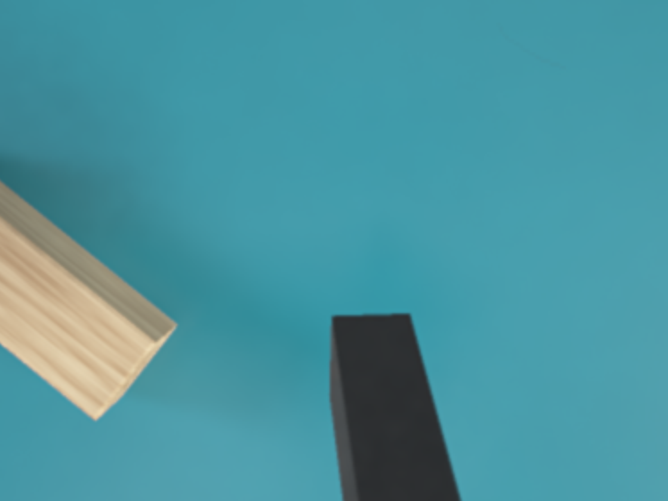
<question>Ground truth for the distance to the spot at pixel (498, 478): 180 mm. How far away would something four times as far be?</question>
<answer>That would be 720 mm.</answer>
